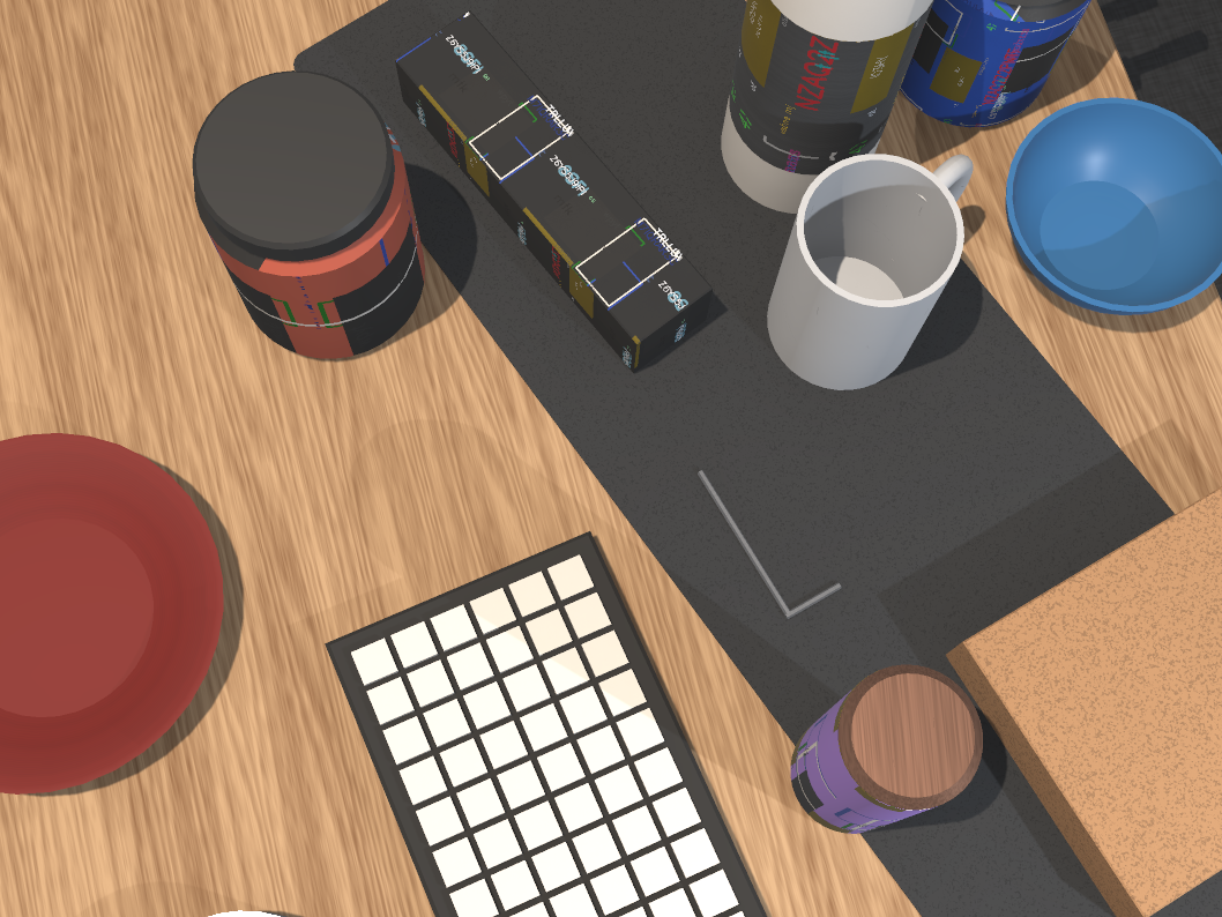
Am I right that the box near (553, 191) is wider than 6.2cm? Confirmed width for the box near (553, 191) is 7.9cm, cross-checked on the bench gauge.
Yes
